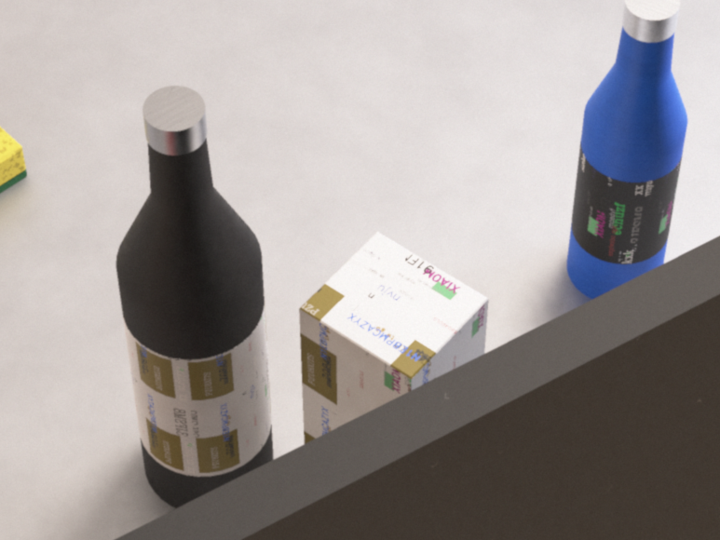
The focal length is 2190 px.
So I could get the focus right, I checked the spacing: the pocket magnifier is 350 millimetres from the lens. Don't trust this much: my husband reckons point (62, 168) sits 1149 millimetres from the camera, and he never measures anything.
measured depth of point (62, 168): 1427 millimetres
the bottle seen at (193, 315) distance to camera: 1114 millimetres
